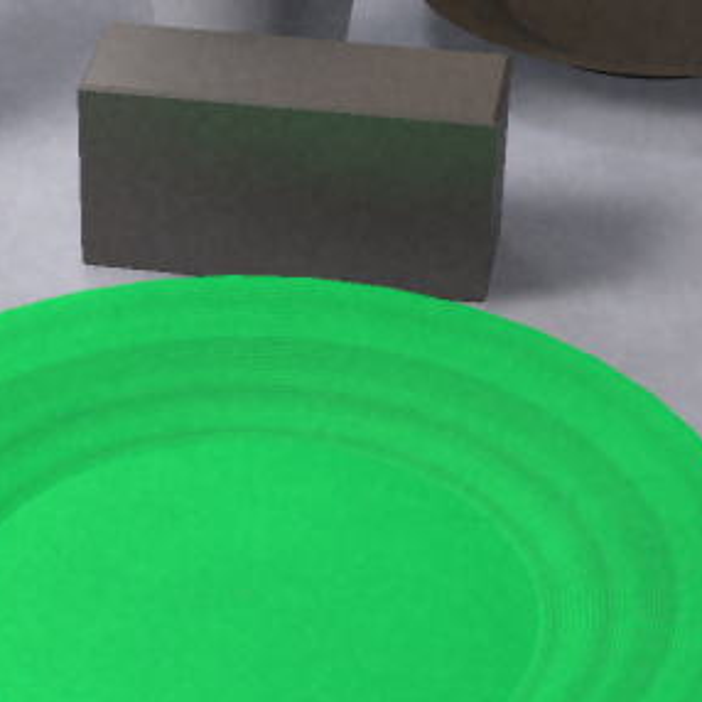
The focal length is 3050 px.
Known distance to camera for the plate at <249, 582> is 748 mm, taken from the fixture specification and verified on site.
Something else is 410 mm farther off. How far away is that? That comes to 1158 mm.
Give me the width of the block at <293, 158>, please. 67 mm
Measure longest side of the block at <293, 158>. 118 mm end to end.
